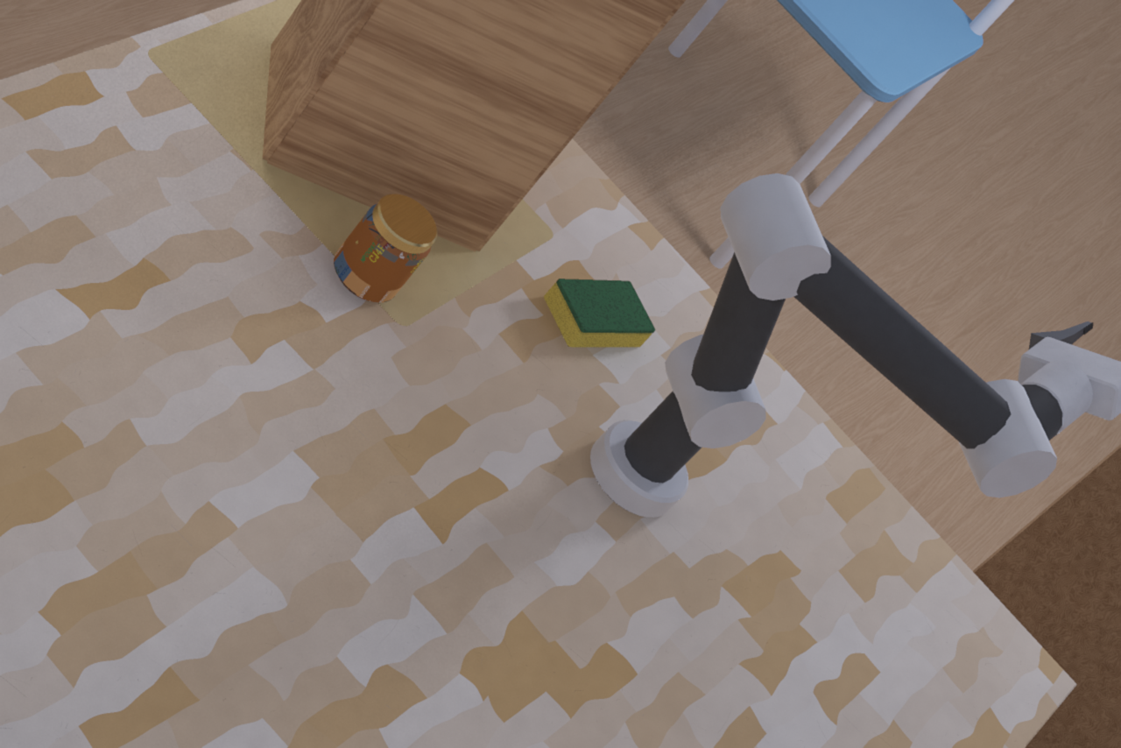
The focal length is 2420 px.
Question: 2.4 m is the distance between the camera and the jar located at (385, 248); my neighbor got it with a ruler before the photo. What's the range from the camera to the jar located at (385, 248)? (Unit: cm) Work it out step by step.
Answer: Distance from the camera ~ 240.0 cm (from the question)
Answer: 240.0 cm
